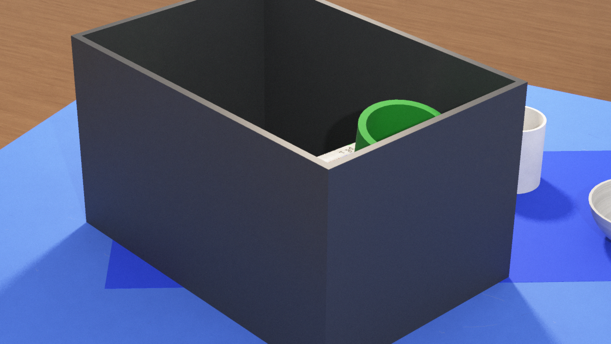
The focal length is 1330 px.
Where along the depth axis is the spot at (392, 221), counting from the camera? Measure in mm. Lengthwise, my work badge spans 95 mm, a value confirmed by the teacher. 1194 mm.
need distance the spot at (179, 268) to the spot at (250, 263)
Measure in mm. 126 mm.
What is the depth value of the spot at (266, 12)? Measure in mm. 1512 mm.
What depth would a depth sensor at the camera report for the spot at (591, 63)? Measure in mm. 3751 mm.
